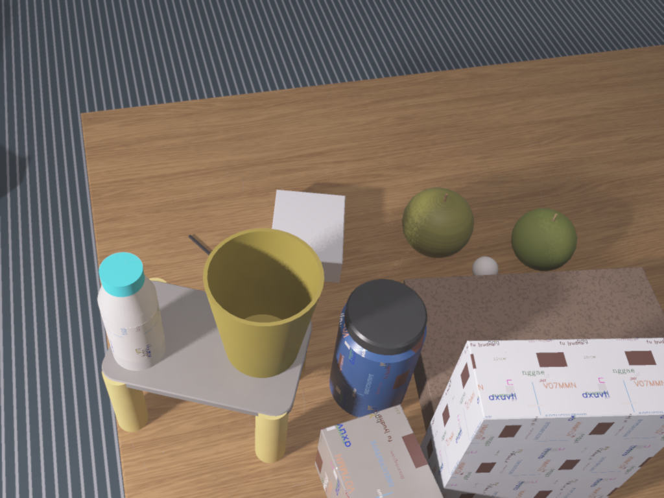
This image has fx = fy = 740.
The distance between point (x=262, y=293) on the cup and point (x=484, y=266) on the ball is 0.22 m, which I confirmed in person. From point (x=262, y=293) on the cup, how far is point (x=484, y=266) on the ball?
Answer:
0.22 m
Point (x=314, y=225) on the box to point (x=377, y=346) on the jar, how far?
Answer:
0.183 m
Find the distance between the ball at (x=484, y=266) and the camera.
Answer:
0.628 m
